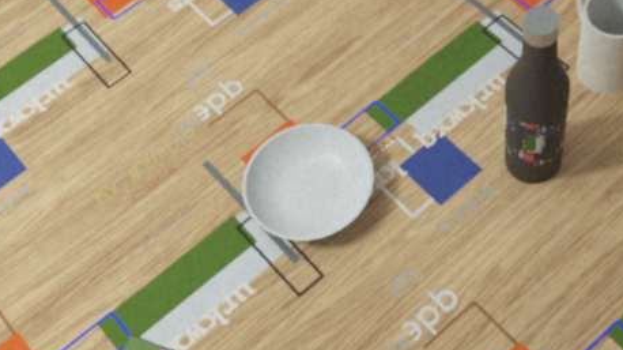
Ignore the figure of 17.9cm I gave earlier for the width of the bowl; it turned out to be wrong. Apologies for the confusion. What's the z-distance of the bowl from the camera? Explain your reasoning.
Physical span ≈ 13.5 cm
Edge pixels: (244, 181), (372, 181)
Apparent span = 372 − 244 = 128 px
Focal length ≈ 890 px
Depth = focal length × physical span ÷ apparent span = 890 × 13.5 ÷ 128 = 93.9 cm
